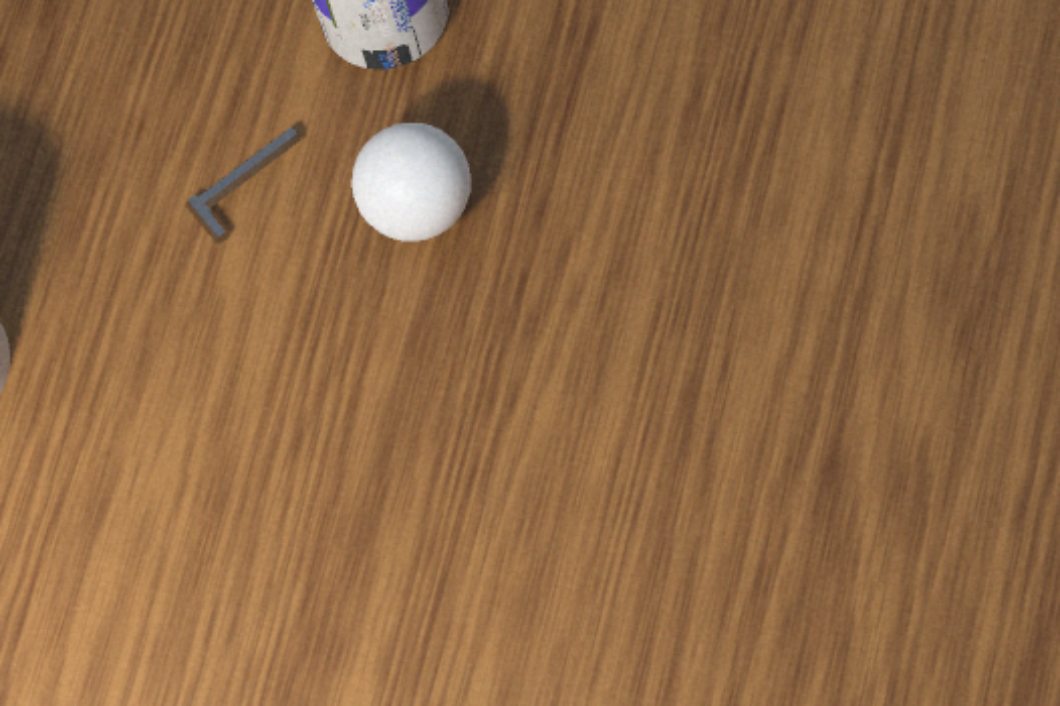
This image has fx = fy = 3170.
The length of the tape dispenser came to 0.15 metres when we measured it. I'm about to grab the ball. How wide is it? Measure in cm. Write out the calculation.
Distance ~ 149.3 cm
Endpoints: (353, 182), (470, 182)
Size in the image = 470 - 353 = 117 px
Real size = distance * size in the image / focal length = 149.3 * 117 / 3170 = 5.5 cm
